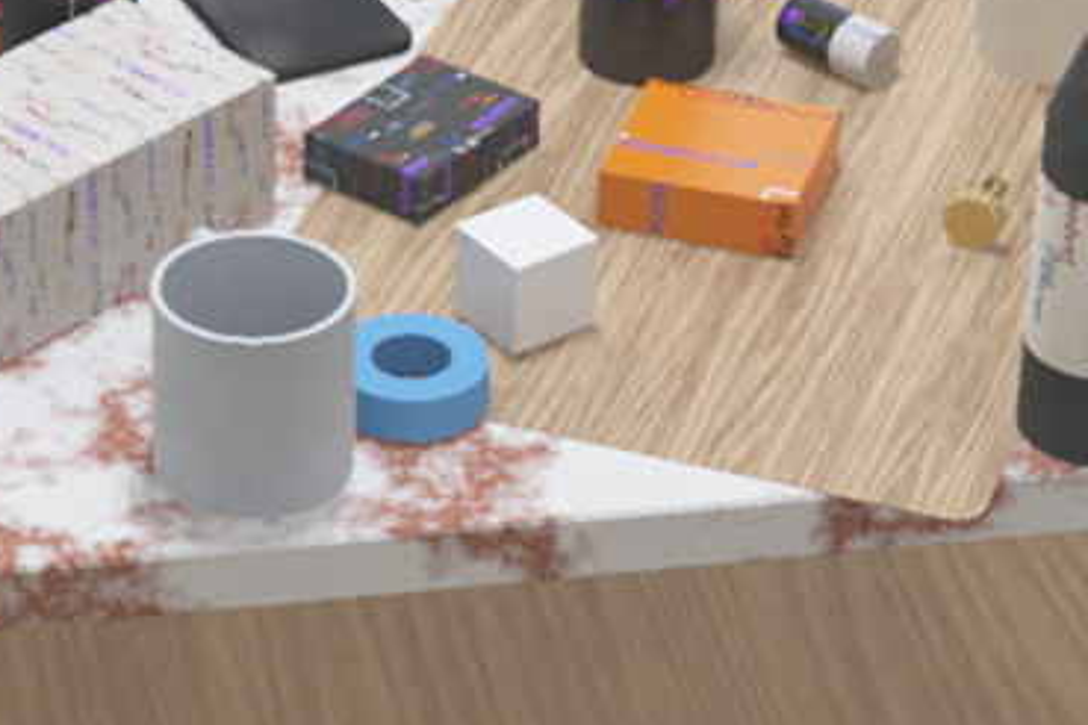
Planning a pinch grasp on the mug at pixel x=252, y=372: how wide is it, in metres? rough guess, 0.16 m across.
0.08 m

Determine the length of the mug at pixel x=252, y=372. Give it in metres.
0.11 m

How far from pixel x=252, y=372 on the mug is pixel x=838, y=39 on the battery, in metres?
0.41 m

